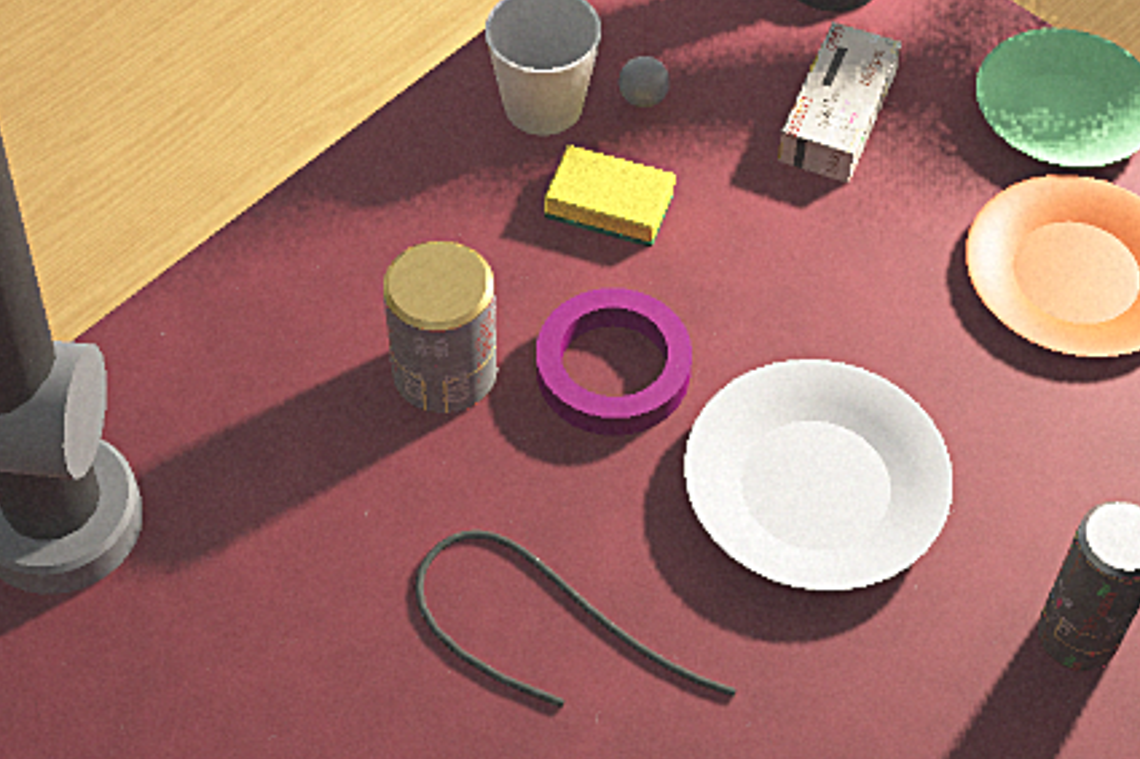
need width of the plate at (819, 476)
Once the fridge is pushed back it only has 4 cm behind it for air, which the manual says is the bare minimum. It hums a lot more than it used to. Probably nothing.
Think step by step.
Distance from the camera ≈ 136.5 cm
Opposite edges: (688, 474), (950, 474)
Apparent size = 950 − 688 = 262 px
Focal length ≈ 2020 px
Physical size = distance from the camera × apparent size / focal length = 136.5 × 262 / 2020 = 17.7 cm
